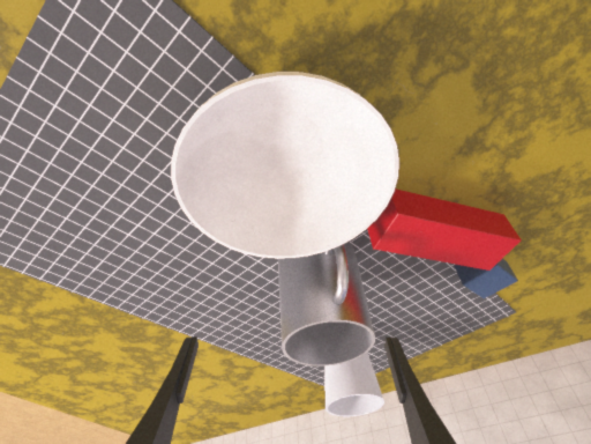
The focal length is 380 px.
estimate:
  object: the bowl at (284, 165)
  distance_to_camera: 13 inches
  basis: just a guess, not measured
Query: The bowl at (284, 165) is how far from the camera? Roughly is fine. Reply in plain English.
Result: 14 inches.
